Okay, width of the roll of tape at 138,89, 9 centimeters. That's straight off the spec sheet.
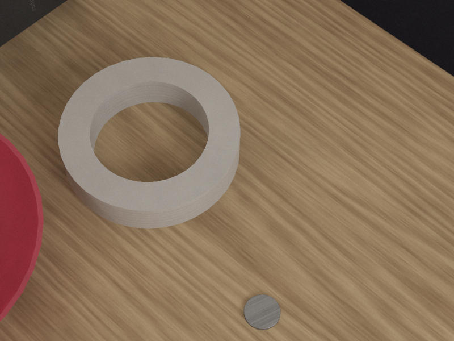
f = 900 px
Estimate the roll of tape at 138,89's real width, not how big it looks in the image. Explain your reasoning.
Actual span ≈ 9.0 cm (your figure)
Answer: 9.0 cm
